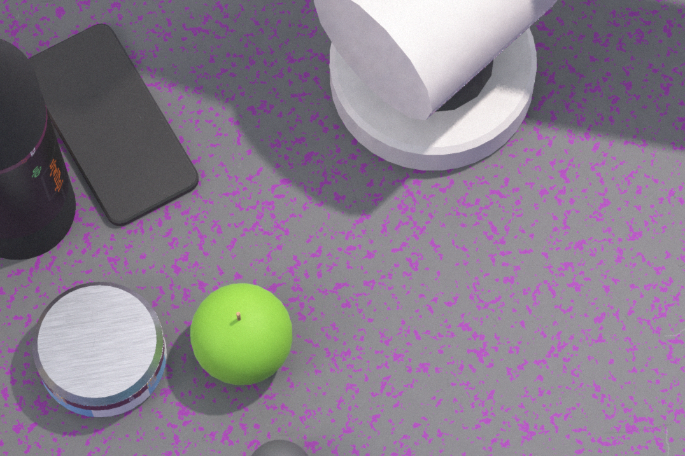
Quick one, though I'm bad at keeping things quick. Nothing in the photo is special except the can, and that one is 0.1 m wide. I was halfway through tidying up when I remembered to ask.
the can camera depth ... 1.71 m.
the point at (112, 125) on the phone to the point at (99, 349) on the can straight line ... 0.21 m.
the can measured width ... 0.1 m.
